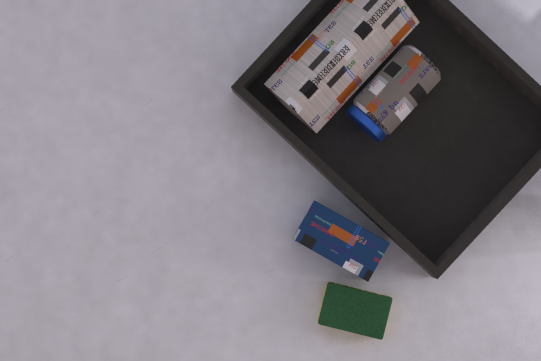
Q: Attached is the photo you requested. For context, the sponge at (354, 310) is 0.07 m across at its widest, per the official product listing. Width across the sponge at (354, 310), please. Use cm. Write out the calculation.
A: Physical size = 7.0 cm, as given
There's nothing to calculate: the width is 7.0 cm.
